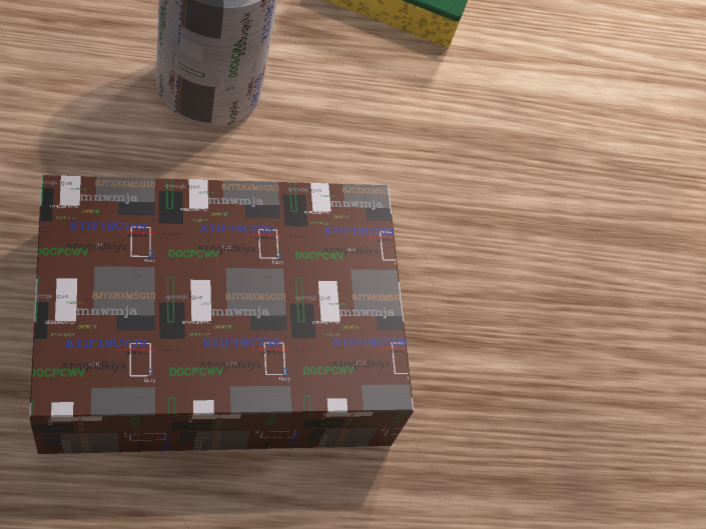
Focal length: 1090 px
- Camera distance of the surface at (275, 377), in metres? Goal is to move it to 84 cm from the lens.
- Around 0.623 meters.
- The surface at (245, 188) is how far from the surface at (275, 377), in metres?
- Approximately 0.128 meters.
